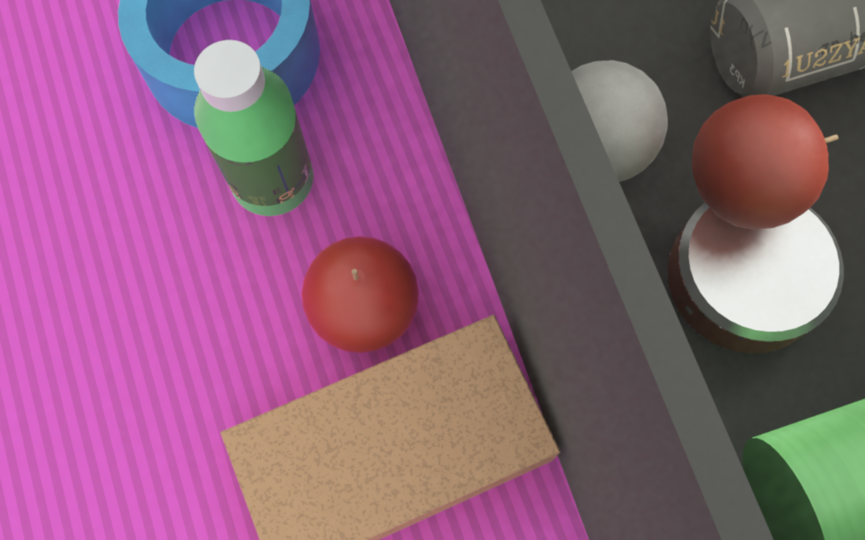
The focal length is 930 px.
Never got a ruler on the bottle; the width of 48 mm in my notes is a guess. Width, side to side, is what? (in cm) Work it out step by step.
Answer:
Depth ≈ 45.5 cm
Endpoints: (209, 149), (293, 105)
Span in the image = √((293 - 209)² + (149 - 105)²) = 95 px
True span = depth · span in the image / focal length = 45.5 · 95 / 930 = 4.6 cm
